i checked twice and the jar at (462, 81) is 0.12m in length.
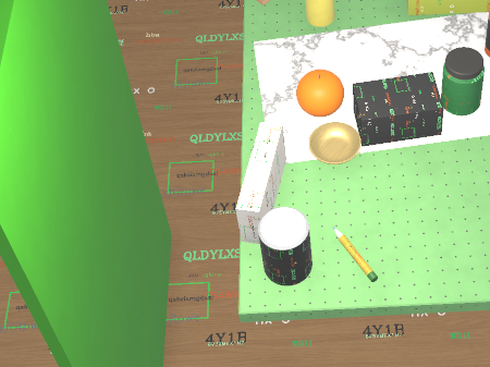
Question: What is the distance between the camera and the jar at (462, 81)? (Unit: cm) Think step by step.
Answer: True size = 12.0 cm (your figure)
Opposite edges: (459, 115), (466, 46)
Apparent size = √((466 − 459)² + (115 − 46)²) = 69 px
Focal length ≈ 1060 px
Depth = focal length × true size / apparent size = 1060 × 12.0 / 69 = 184.3 cm
